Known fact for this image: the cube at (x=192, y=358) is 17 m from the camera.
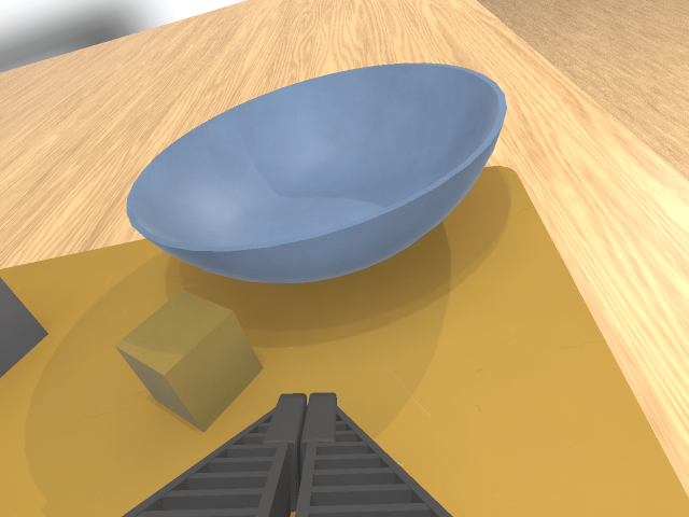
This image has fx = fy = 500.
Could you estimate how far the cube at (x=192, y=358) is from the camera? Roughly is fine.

I think there's been a mix-up: it looks like 17 cm, not 17 m.

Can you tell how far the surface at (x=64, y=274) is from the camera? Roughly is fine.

~31 cm

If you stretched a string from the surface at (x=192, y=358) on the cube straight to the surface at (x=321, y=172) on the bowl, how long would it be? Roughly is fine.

~17 cm

